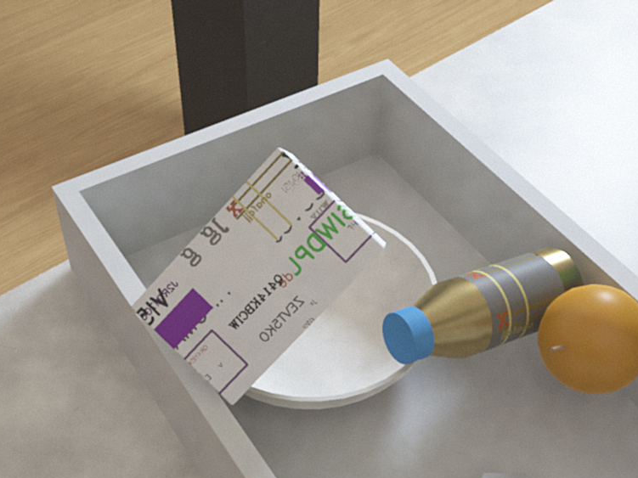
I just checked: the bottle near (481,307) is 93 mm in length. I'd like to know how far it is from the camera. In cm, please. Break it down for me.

True size = 9.3 cm (from the question)
Edge pixels: (385, 342), (581, 277)
Size in the image = √((581 − 385)² + (342 − 277)²) = 206 px
Focal length ≈ 1040 px
Distance = focal length × true size ÷ size in the image = 1040 × 9.3 ÷ 206 = 47.0 cm
